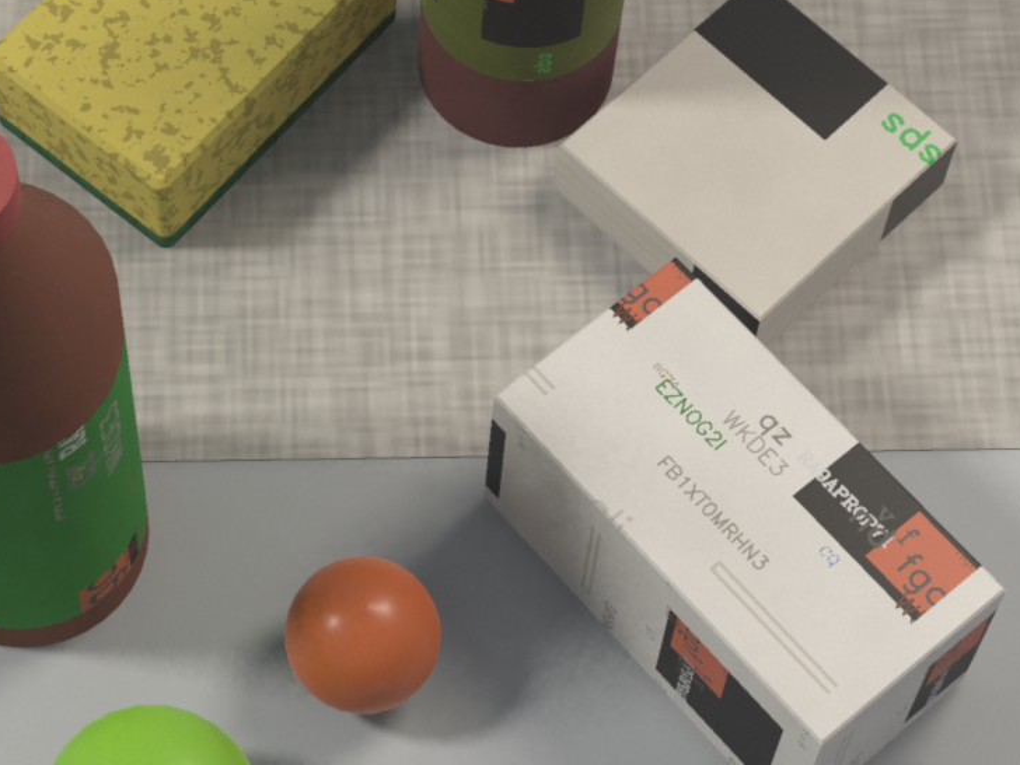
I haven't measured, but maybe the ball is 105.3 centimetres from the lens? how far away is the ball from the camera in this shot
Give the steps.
Physical size ≈ 4.2 cm
Endpoints: (307, 579), (418, 690)
Size in pixels = sqrt((418 - 307)^2 + (690 - 579)^2) = 157 px
Focal length ≈ 3310 px
Distance = focal length * physical size / size in pixels = 3310 * 4.2 / 157 = 88.5 cm
